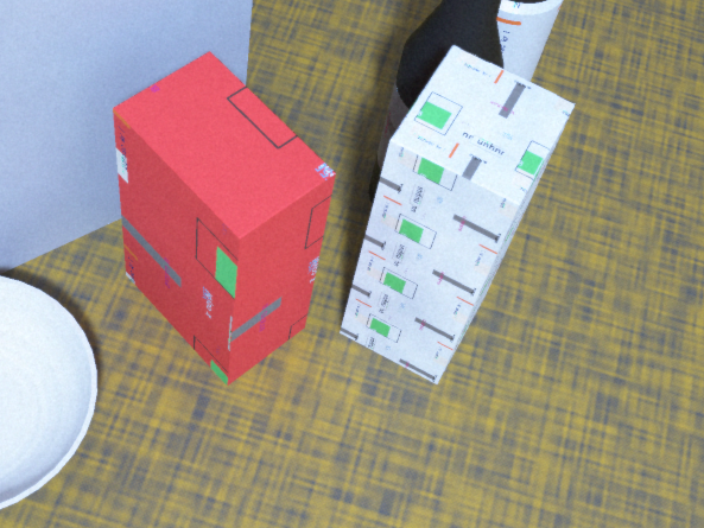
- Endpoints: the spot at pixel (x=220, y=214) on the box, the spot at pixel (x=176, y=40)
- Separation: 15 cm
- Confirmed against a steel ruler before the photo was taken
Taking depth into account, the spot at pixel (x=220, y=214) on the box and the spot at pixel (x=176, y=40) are 15 cm apart.
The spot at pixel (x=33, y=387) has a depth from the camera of 77 cm.
